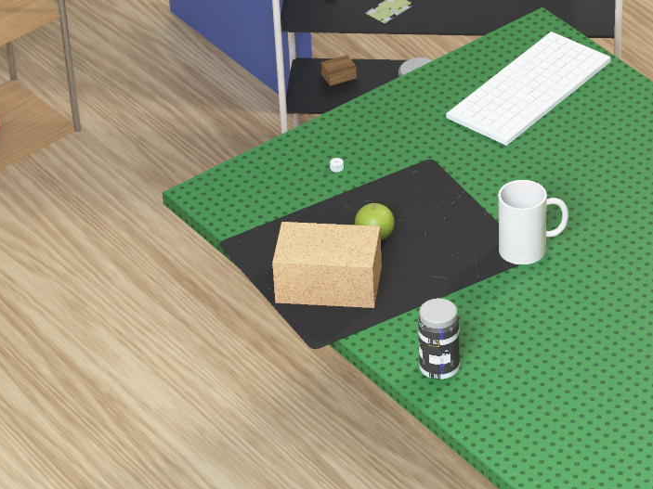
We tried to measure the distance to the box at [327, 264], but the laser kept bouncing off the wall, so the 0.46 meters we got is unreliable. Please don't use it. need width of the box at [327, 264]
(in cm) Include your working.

Distance ≈ 442.4 cm
Edge pixels: (272, 262), (381, 267)
Size in pixels = √((381 − 272)² + (267 − 262)²) = 109 px
Focal length ≈ 2800 px
True size = distance × size in pixels ÷ focal length = 442.4 × 109 ÷ 2800 = 17.2 cm
